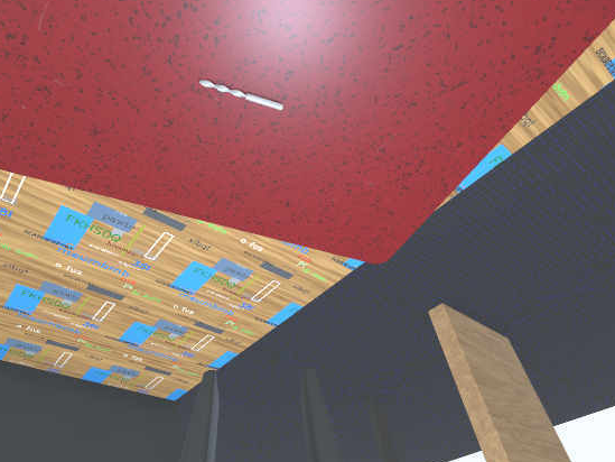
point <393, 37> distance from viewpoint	35.1 cm
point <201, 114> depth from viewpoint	37.1 cm
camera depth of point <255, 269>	53.5 cm
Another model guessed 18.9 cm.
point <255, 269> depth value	53.5 cm
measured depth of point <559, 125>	164.4 cm
